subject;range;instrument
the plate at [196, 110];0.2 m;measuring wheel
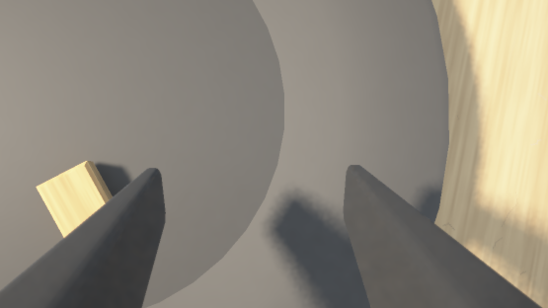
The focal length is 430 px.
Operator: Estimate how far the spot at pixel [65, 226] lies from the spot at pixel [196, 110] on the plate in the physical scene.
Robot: Straight line: 0.076 m.
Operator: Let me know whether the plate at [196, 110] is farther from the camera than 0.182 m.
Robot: yes
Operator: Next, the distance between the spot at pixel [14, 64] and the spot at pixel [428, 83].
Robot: Straight line: 0.187 m.
